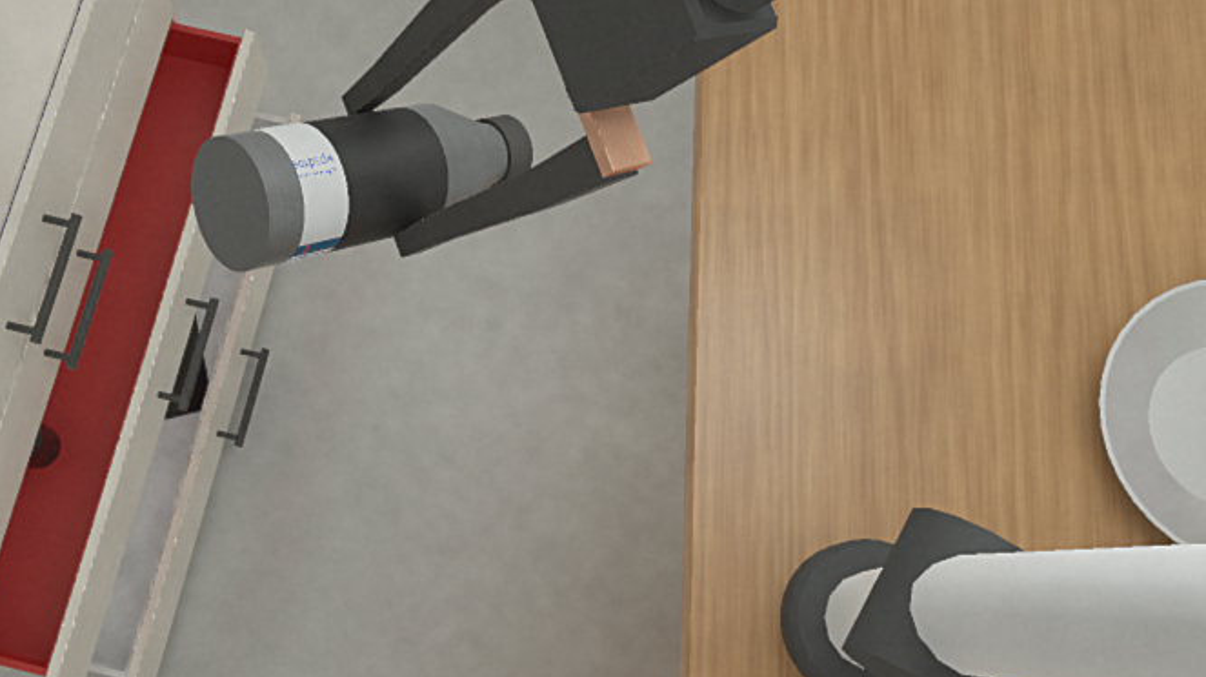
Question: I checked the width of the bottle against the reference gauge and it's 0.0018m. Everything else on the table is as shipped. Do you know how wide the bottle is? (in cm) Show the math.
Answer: 0.0018m can't be right, so I'll go by the picture.
Distance ≈ 51.4 cm
Edges: (349, 115), (376, 238)
Span in the image = sqrt((376 - 349)^2 + (238 - 115)^2) = 126 px
Focal length ≈ 1370 px
Physical span = distance * span in the image / focal length = 51.4 * 126 / 1370 = 4.7 cm
